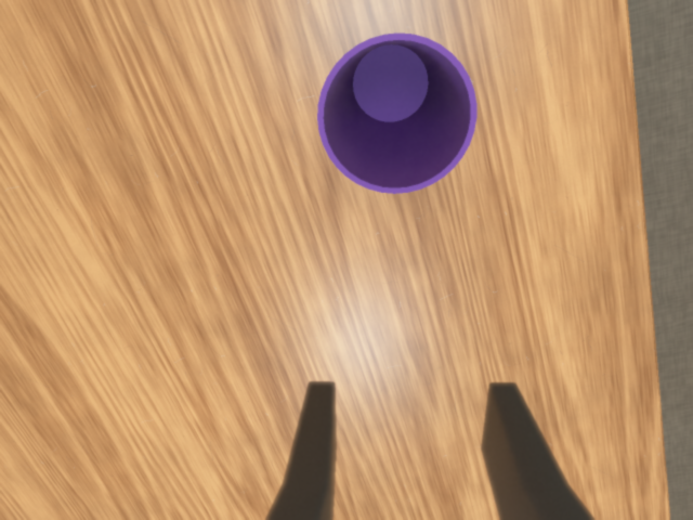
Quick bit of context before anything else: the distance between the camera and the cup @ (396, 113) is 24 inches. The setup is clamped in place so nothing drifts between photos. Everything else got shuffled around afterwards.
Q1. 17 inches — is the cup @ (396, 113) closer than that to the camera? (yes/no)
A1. no

